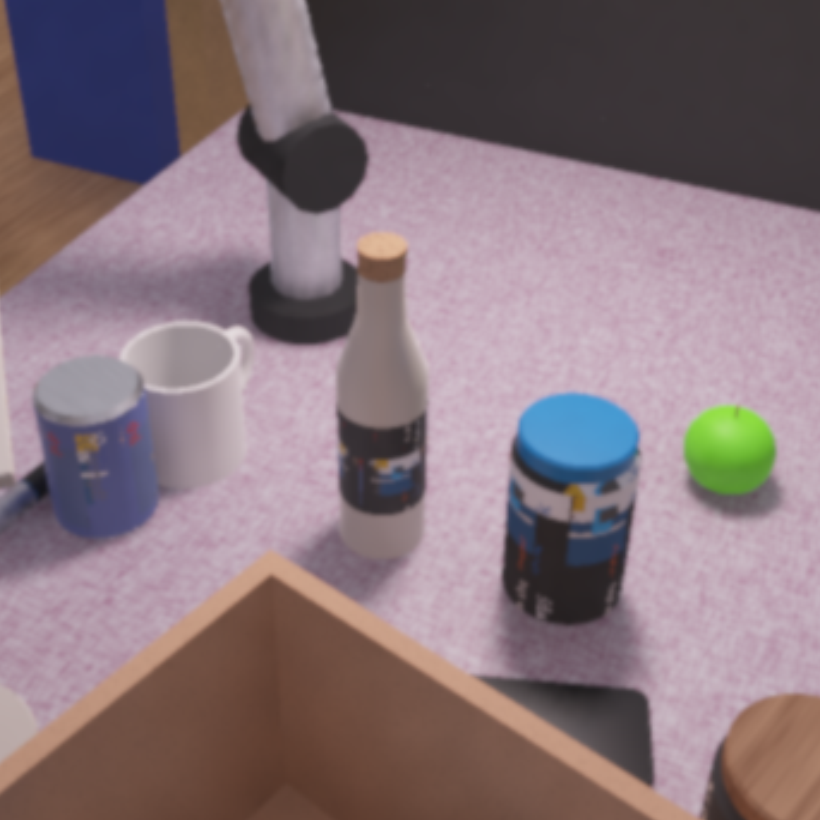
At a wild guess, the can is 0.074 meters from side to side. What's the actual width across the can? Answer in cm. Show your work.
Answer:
Distance: about 87.1 cm
Opposite edges: (43, 458), (149, 437)
Apparent size = sqrt((149 - 43)^2 + (458 - 437)^2) = 108 px
Focal length: about 1310 px
Actual size = distance * apparent size / focal length = 87.1 * 108 / 1310 = 7.2 cm
